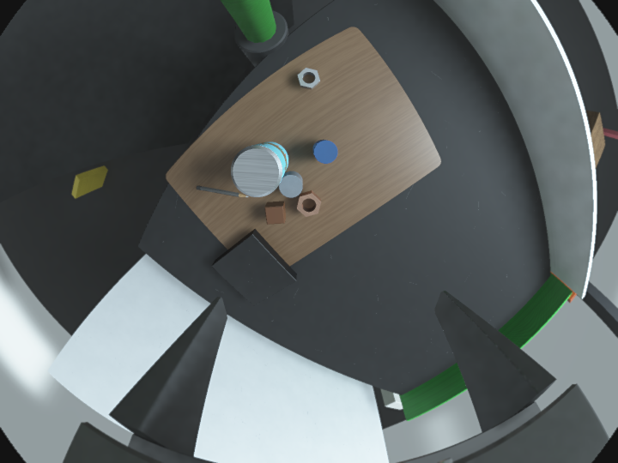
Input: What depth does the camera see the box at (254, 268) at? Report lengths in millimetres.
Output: 435 millimetres
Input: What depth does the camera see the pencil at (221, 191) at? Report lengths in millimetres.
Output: 388 millimetres
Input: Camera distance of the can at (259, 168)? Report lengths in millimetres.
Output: 263 millimetres
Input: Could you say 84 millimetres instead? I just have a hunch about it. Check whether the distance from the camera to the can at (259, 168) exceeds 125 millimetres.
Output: yes
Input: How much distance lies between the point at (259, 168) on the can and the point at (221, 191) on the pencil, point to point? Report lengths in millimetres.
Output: 160 millimetres
